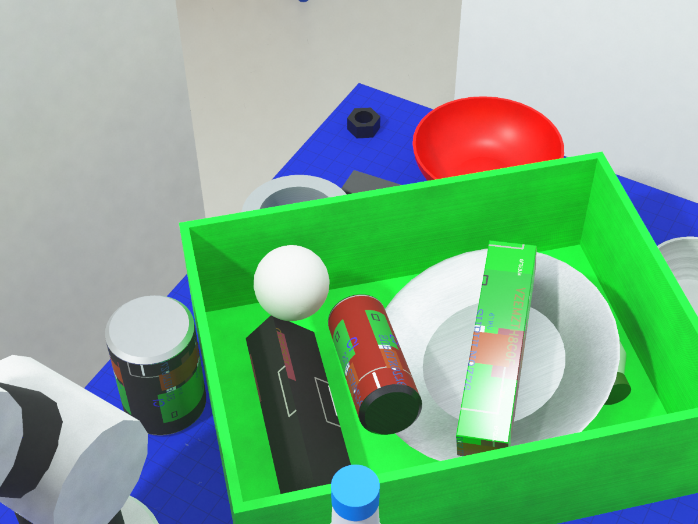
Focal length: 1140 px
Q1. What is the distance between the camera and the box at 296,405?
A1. 94.8 cm.

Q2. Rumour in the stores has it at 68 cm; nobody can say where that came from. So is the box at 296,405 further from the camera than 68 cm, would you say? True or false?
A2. True.

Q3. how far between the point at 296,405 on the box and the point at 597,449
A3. 24.7 cm.

